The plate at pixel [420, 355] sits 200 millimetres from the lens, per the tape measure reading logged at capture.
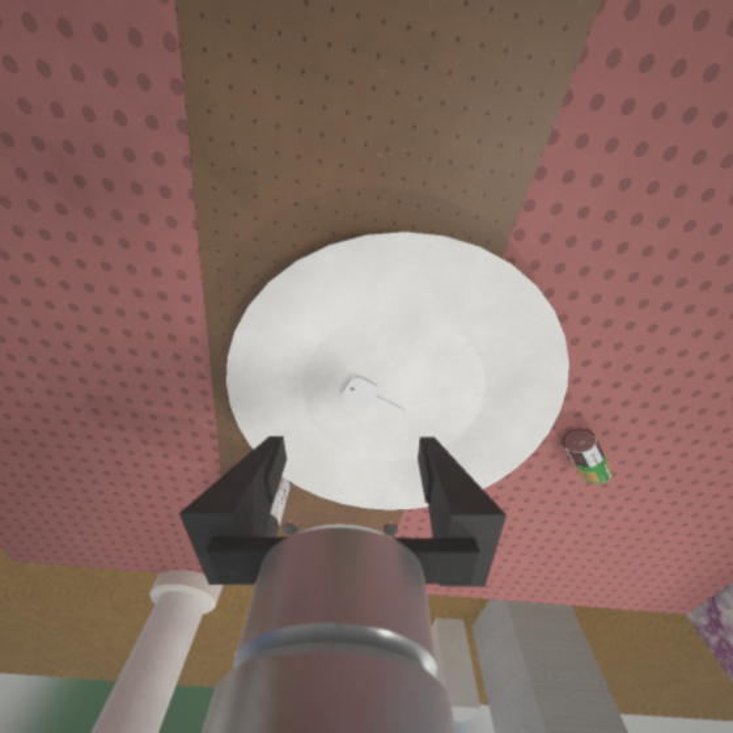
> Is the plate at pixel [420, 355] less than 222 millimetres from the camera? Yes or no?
yes
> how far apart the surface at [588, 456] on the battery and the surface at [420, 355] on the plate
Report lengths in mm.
138 millimetres
